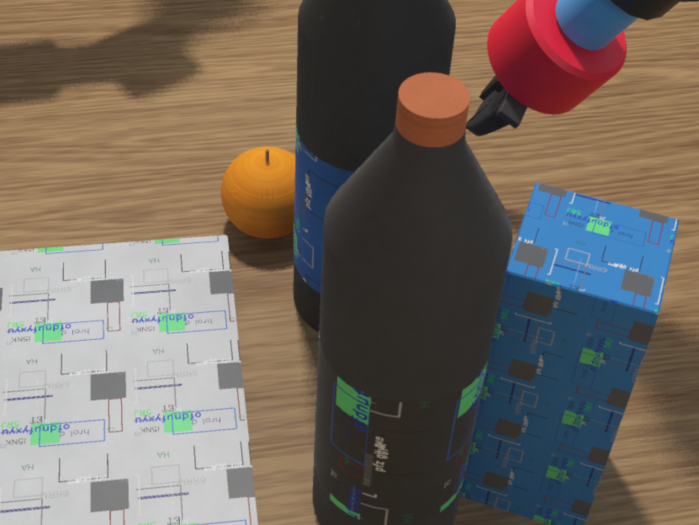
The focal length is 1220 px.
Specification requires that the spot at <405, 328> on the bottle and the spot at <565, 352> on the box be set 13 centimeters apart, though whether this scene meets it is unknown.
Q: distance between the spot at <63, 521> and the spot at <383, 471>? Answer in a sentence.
That's roughly 19.1 centimeters.

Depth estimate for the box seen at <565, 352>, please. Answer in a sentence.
The box seen at <565, 352> sits about 61.9 centimeters away.

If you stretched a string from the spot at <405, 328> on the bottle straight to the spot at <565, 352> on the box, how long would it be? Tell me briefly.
Just about 10.7 centimeters.

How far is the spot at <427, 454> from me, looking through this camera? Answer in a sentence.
It's 63.3 centimeters away.

